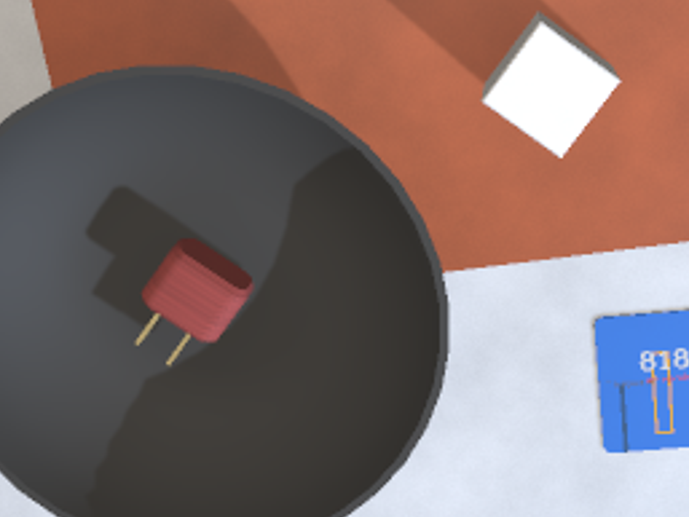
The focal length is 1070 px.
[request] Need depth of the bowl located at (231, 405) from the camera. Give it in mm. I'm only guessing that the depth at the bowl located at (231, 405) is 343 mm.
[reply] About 404 mm.
